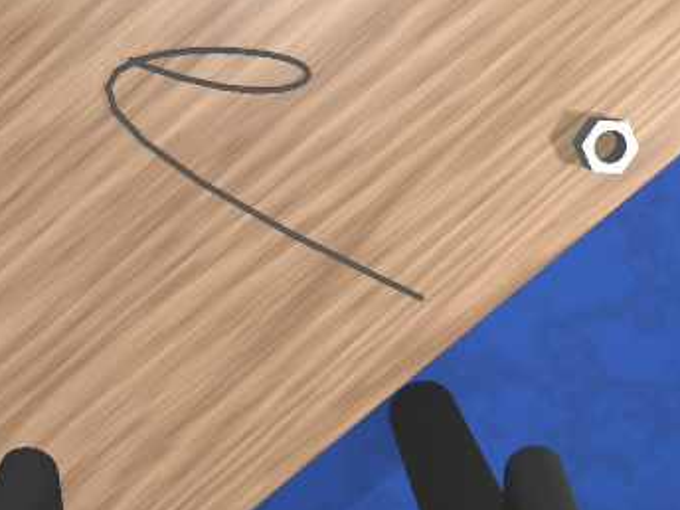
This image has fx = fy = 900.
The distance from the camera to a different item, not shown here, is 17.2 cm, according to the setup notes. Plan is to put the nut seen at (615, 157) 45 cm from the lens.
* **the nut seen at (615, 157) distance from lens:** 44.7 cm
